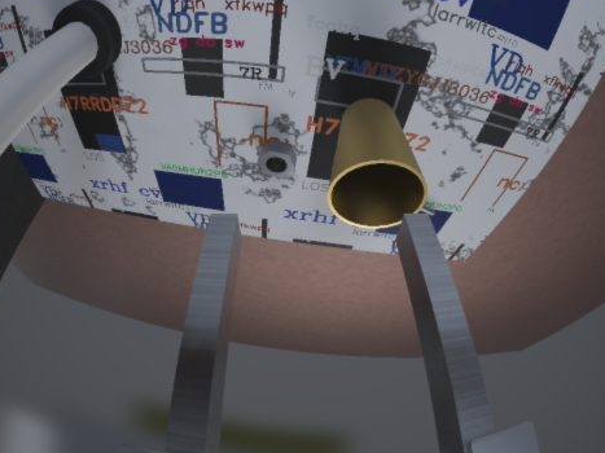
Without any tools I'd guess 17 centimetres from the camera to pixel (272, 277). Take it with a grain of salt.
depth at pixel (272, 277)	248.9 centimetres.
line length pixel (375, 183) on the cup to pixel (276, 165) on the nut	12.6 centimetres.
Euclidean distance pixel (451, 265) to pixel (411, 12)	224.6 centimetres.
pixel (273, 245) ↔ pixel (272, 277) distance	48.8 centimetres.
